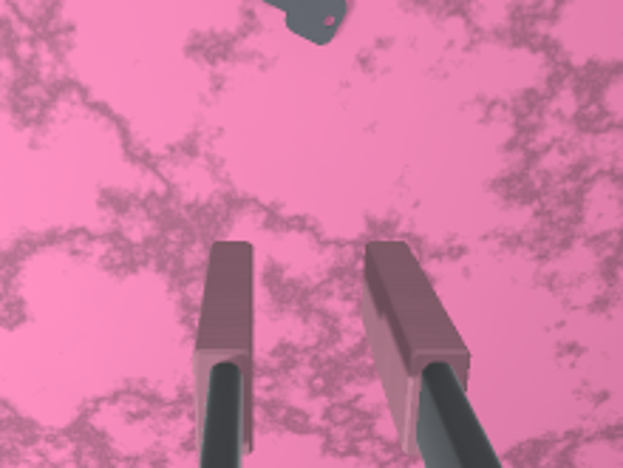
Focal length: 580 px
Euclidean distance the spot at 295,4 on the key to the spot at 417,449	6.1 inches
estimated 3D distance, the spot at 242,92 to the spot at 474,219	4.3 inches
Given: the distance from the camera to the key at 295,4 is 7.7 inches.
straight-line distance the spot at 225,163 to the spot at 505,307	5.5 inches
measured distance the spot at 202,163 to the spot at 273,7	2.6 inches
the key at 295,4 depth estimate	7.7 inches
